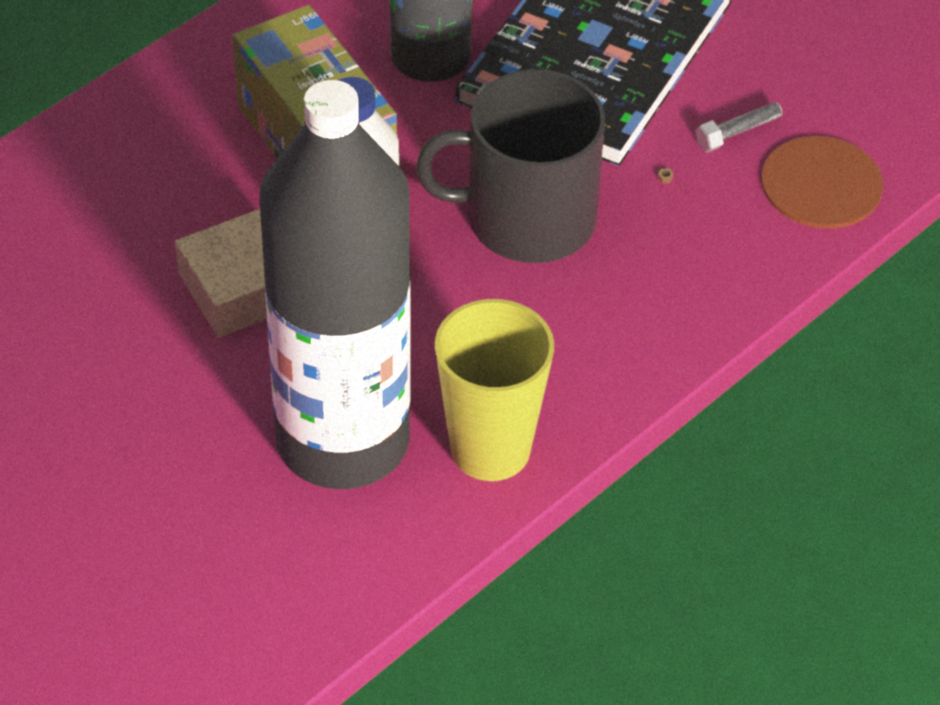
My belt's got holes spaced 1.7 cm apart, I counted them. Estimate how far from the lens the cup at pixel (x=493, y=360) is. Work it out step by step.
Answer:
Actual span ~ 11.9 cm
Endpoints: (464, 472), (505, 300)
Span in pixels = sqrt((505 - 464)**2 + (472 - 300)**2) = 177 px
Focal length ~ 2570 px
Depth = focal length * actual span / span in pixels = 2570 * 11.9 / 177 = 172.8 cm
